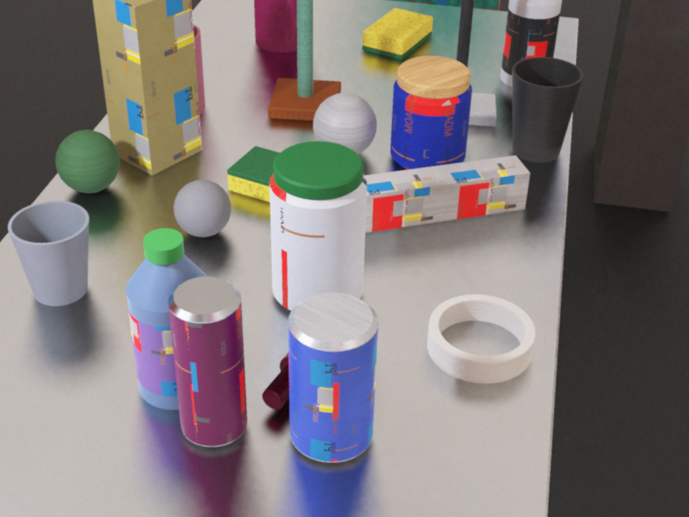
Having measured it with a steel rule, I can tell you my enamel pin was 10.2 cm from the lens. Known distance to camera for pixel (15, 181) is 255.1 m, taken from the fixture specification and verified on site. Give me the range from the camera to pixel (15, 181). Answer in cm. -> 255.1 m can't be right. It looks like about 255.1 cm.
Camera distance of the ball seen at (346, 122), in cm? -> 113.5 cm
